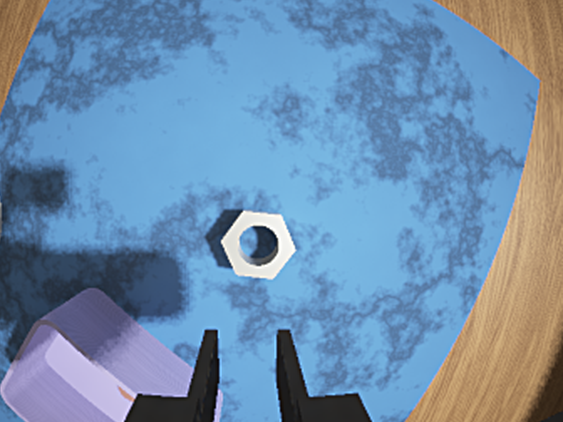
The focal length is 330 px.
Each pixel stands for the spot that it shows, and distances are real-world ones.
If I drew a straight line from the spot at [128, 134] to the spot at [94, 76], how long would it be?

55 millimeters

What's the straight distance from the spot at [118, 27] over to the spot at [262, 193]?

162 millimeters

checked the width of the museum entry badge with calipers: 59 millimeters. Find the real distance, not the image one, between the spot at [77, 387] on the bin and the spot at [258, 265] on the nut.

190 millimeters

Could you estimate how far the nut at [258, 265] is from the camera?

195 millimeters

